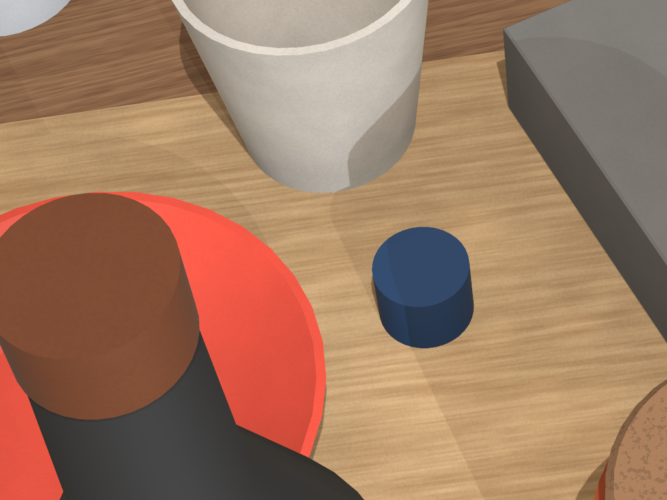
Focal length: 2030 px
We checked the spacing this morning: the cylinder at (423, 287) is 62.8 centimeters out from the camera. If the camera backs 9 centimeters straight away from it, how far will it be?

It works out to 71.8 centimeters.

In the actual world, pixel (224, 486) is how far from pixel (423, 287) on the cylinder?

I get 29.6 centimeters.

